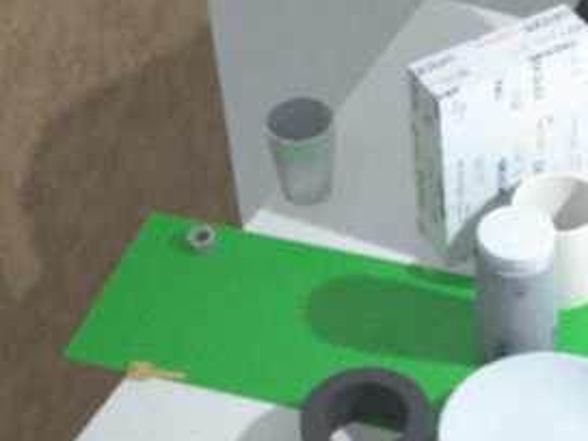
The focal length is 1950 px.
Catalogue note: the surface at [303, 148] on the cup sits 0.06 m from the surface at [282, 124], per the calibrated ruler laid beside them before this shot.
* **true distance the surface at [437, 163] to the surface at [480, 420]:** 0.23 m.
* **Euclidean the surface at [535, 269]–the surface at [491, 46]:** 0.21 m.
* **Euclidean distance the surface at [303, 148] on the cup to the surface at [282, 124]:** 0.06 m.
